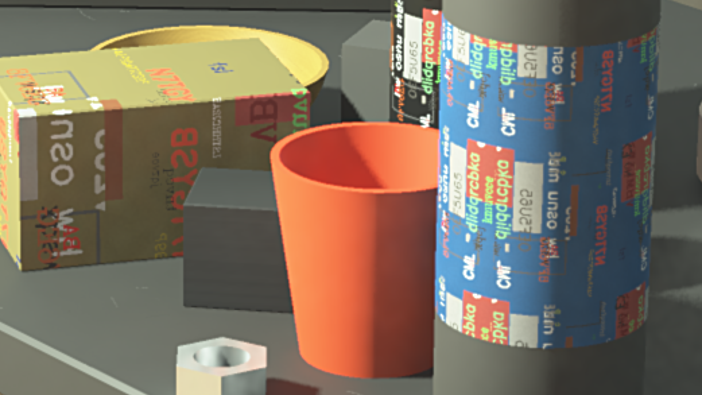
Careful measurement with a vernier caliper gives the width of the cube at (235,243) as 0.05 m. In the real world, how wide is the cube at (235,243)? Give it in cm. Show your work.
Actual span = 5.0 cm (as stated)
So the width is 5.0 cm.
